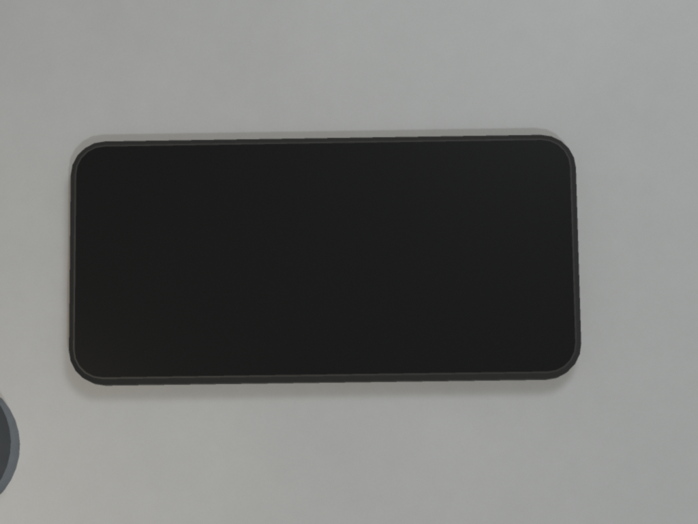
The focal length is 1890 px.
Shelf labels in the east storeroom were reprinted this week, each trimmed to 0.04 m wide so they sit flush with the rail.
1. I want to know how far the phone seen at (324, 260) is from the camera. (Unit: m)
I'd say 0.58 m.
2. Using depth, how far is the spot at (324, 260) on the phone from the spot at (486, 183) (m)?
About 0.06 m apart.
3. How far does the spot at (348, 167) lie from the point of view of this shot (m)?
About 0.58 m from the camera.
